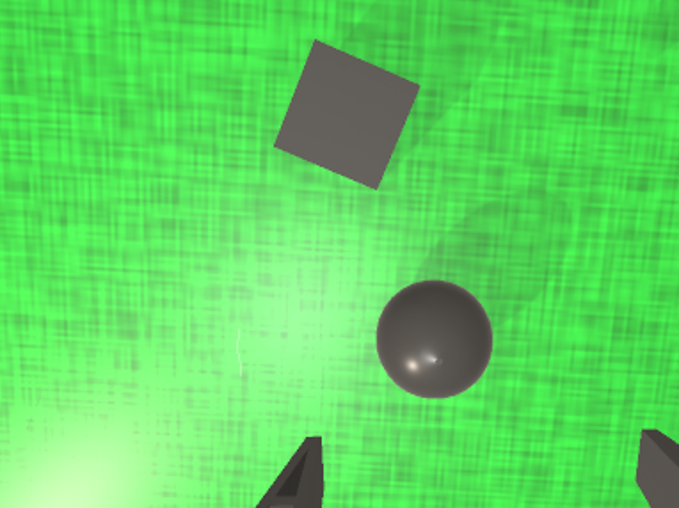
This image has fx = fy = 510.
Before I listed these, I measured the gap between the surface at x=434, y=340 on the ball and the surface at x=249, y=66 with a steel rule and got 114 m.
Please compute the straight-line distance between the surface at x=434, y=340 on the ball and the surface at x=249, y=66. About 114 mm, going by the photo. Is 114 m a typo?
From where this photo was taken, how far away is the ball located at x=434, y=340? Roughly 154 mm.
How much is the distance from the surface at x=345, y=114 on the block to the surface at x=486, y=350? roughly 86 mm
